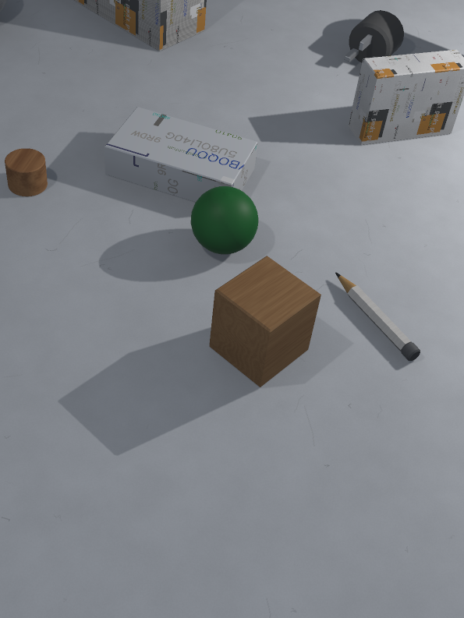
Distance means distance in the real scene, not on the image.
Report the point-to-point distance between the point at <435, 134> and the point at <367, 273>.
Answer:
approx. 19.7cm
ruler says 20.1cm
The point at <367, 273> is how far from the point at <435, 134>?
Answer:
20.1cm
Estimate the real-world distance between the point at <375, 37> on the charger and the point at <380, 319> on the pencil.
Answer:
approx. 34.9cm
